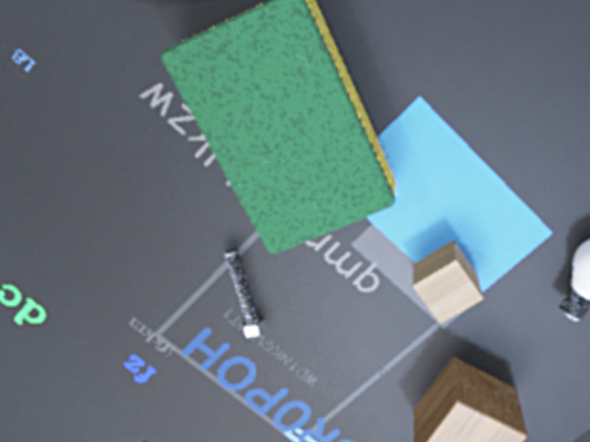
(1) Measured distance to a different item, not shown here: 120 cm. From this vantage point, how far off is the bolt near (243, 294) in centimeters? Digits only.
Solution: 31.9
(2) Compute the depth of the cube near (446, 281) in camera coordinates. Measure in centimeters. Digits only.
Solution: 28.8
